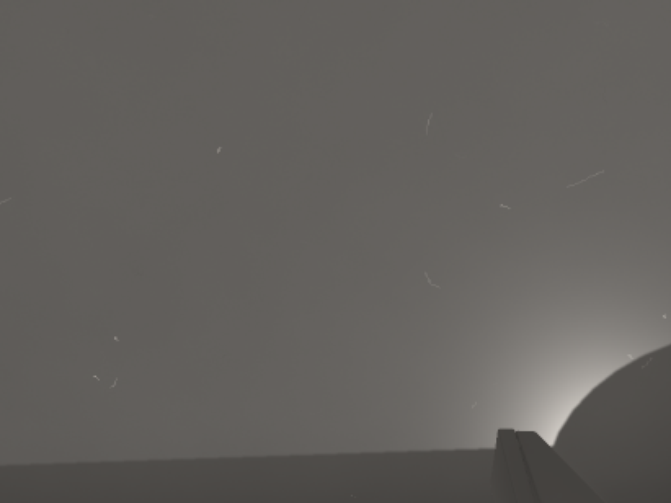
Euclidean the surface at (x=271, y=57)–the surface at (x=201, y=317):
74 mm
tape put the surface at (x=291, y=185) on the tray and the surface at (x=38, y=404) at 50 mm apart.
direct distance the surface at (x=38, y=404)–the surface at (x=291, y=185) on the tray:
50 mm
